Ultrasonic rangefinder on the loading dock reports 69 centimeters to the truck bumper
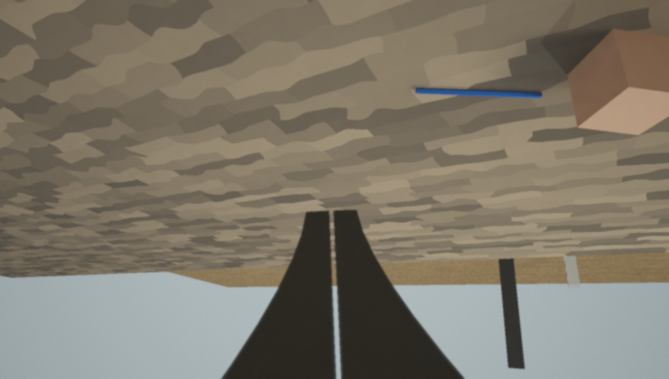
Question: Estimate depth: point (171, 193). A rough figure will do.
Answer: 42 centimeters.

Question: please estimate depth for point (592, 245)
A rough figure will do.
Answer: 48 centimeters.

